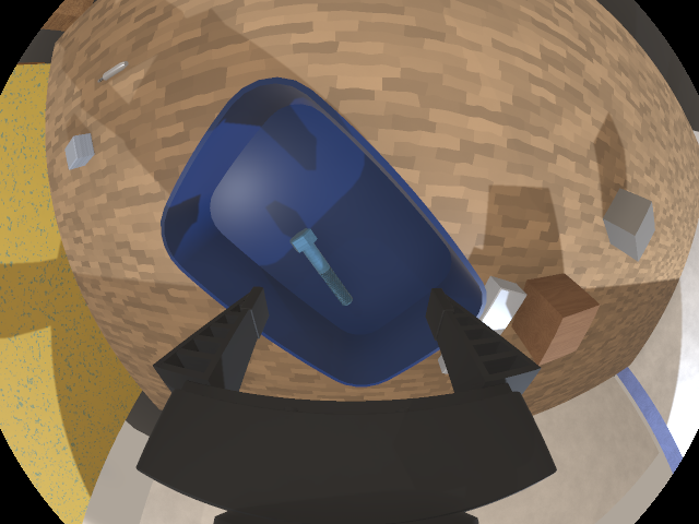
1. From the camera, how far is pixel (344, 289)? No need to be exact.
18 centimetres.
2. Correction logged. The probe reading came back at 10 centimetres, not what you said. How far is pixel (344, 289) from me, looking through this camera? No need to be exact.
10 centimetres.
